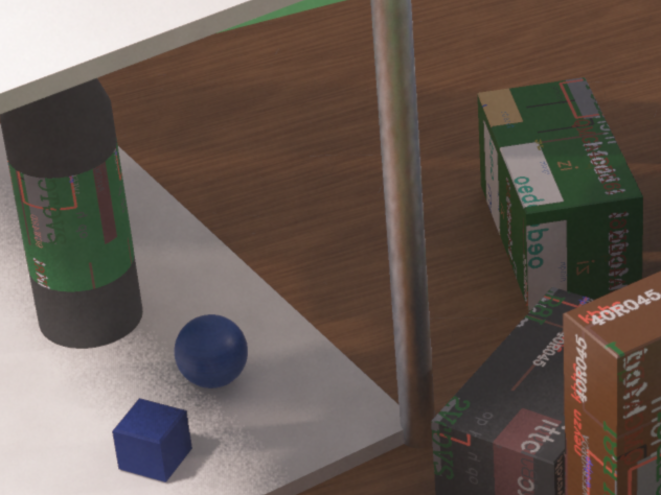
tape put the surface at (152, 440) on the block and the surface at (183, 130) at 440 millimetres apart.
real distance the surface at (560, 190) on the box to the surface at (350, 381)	196 millimetres
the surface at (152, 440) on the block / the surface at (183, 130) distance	440 millimetres
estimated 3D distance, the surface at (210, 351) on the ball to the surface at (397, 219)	188 millimetres
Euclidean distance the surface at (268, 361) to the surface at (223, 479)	121 millimetres
